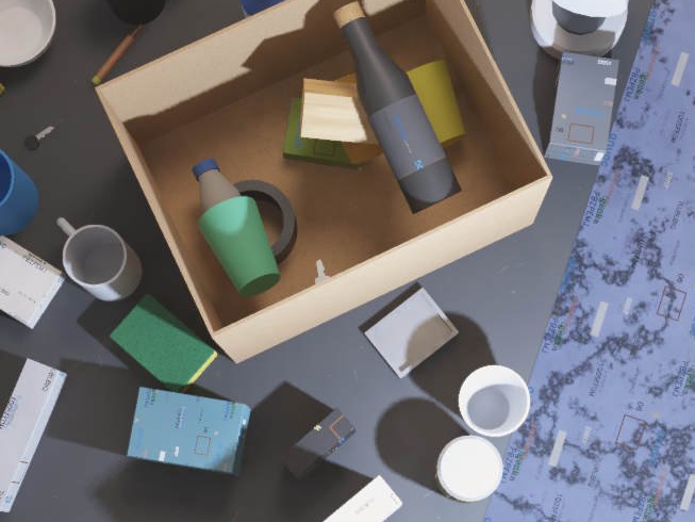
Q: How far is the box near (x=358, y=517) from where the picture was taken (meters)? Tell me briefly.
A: The camera depth at the box near (x=358, y=517) is 1.44 m.
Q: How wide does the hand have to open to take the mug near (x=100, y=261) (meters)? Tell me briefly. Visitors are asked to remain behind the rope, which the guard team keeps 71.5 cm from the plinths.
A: Measured across, the mug near (x=100, y=261) comes to 0.11 m.
